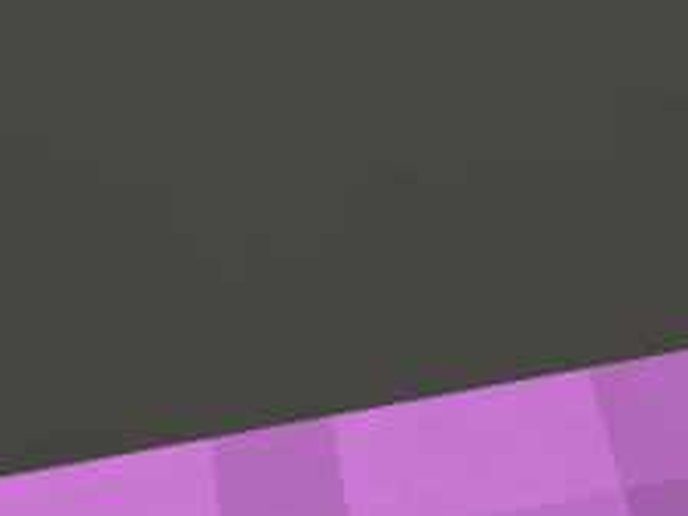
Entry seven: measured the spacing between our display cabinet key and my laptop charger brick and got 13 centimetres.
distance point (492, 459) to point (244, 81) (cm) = 8.1
